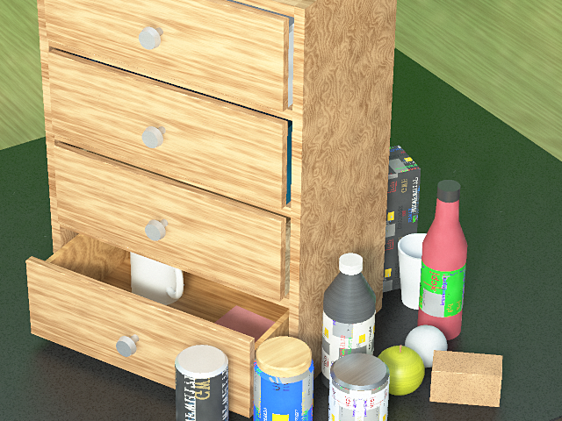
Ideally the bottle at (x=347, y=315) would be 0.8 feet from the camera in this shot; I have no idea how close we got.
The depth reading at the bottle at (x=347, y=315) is 8 feet.
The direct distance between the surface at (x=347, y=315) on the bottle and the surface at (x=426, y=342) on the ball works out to 0.5 feet.
